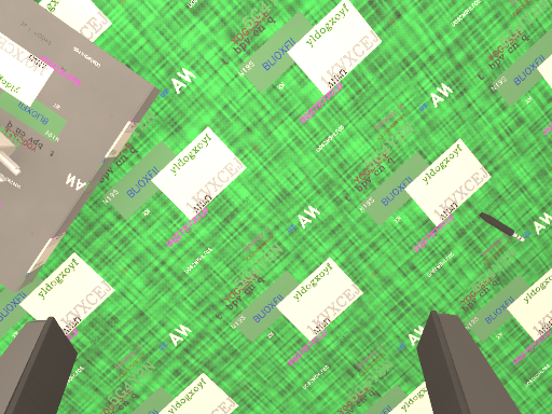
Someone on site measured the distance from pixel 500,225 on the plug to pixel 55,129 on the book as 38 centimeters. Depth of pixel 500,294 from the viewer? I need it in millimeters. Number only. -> 409
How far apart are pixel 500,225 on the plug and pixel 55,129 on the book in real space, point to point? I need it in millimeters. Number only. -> 380
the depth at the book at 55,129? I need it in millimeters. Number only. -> 324
